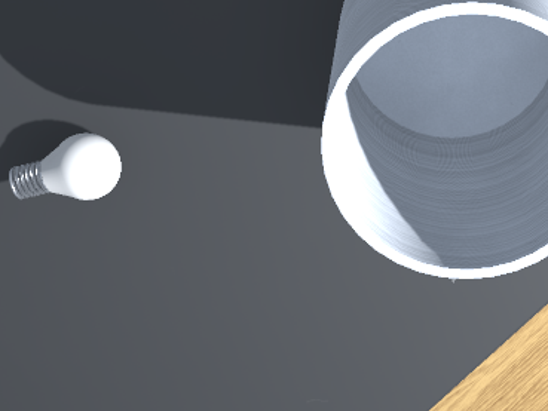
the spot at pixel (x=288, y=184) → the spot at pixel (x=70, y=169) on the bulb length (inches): 3
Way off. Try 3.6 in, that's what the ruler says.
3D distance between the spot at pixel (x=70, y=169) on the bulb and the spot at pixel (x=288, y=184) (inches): 3.6
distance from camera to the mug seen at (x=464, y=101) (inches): 19.4
